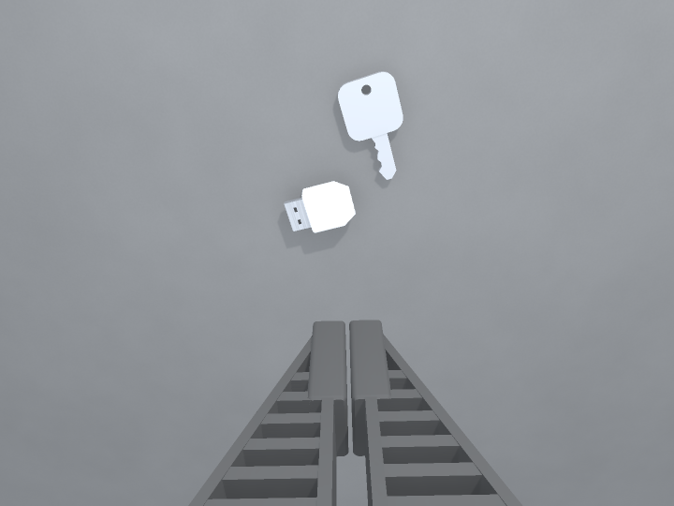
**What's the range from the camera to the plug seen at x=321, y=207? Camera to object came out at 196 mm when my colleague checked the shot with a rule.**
In camera coordinates, the plug seen at x=321, y=207 has a depth of 196 mm.

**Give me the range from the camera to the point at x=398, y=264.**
The camera is separated from the point at x=398, y=264 by 220 mm.

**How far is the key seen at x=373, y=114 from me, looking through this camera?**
The camera depth at the key seen at x=373, y=114 is 183 mm.

